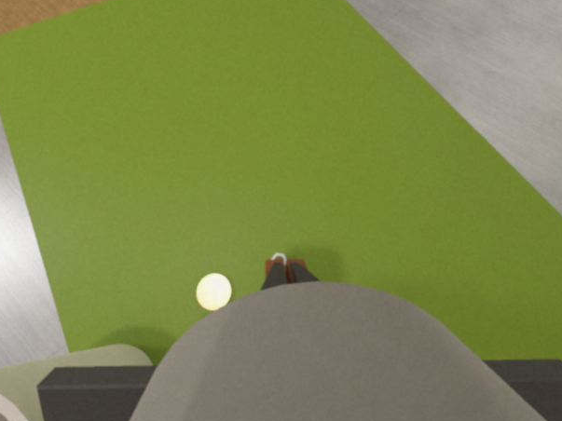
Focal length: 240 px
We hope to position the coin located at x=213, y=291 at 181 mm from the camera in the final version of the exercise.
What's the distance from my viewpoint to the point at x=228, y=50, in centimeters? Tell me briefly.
Depth: 21.8 cm.

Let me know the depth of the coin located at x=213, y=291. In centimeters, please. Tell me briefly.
15.7 cm or so.

